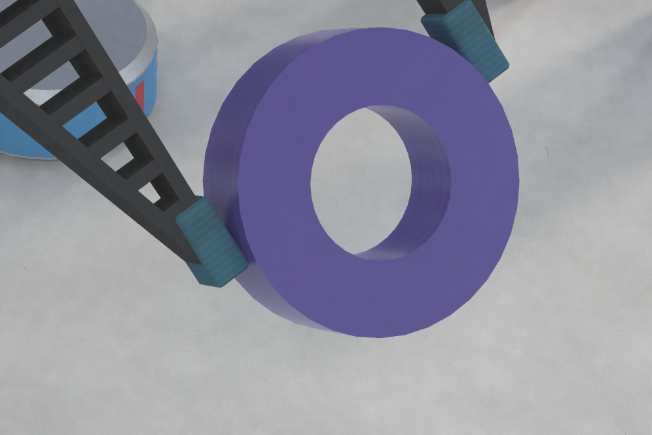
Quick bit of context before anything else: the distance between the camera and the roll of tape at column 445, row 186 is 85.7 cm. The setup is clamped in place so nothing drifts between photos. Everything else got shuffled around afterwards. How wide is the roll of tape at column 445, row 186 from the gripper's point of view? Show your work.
Depth = 85.7 cm (given)
Opposite edges: (203, 167), (518, 194)
Size in pixels = sqrt((518 - 203)^2 + (194 - 167)^2) = 316 px
Focal length: about 3050 px
Actual size = depth * size in pixels / focal length = 85.7 * 316 / 3050 = 8.9 cm
